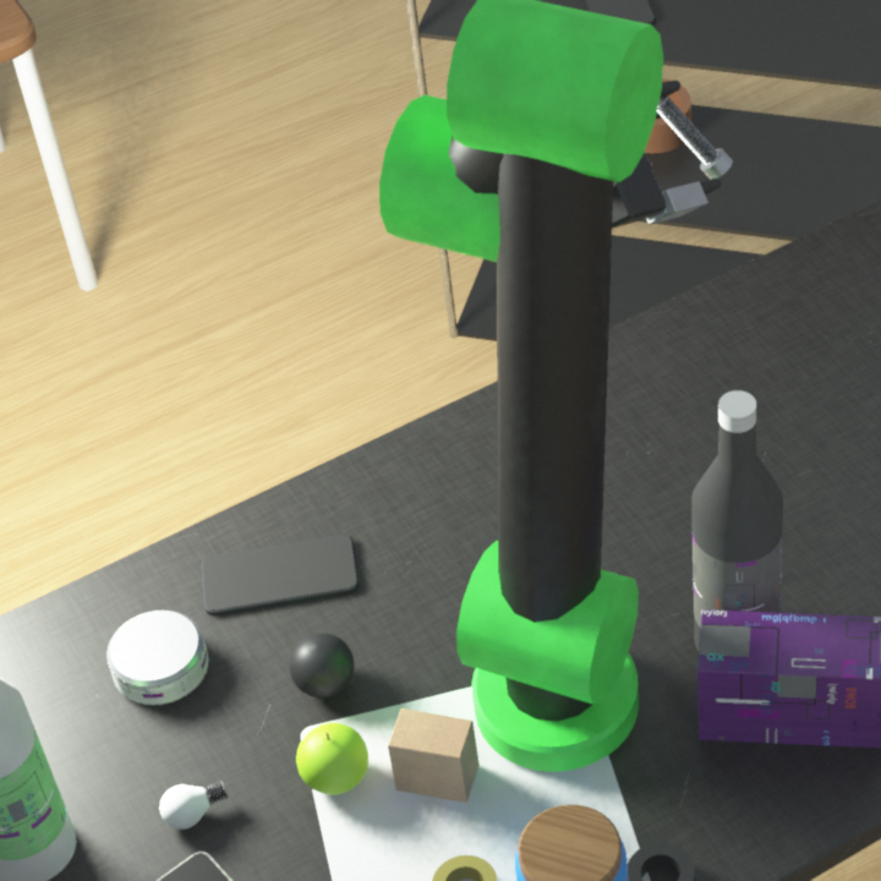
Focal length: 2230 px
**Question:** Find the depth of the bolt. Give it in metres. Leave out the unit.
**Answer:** 1.89

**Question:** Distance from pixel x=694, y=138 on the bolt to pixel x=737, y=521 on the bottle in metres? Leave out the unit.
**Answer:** 0.33

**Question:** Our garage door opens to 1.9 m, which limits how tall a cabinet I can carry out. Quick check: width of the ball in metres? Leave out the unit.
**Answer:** 0.06

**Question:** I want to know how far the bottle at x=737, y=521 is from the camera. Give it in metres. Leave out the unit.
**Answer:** 1.82

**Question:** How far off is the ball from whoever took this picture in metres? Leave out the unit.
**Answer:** 1.93

